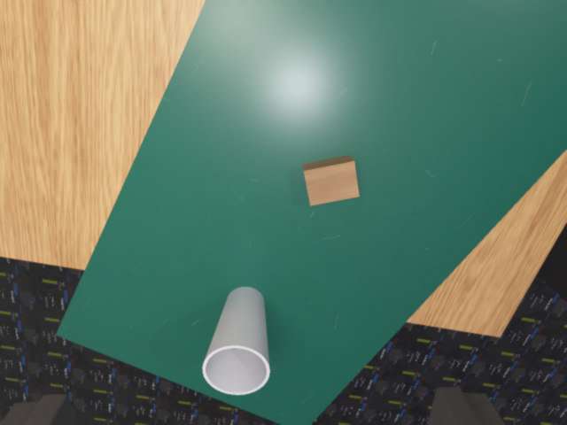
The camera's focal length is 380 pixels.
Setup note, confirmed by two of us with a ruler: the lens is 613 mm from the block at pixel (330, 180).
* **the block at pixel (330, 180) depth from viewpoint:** 613 mm.
